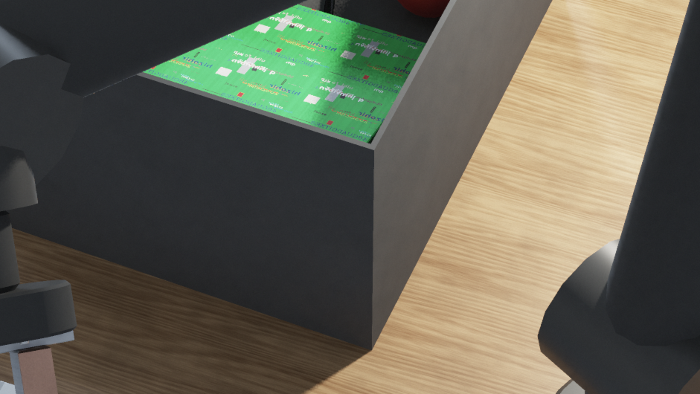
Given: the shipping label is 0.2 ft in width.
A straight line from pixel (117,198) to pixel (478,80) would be 0.9 ft long.
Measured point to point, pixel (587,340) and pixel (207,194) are 1 ft apart.
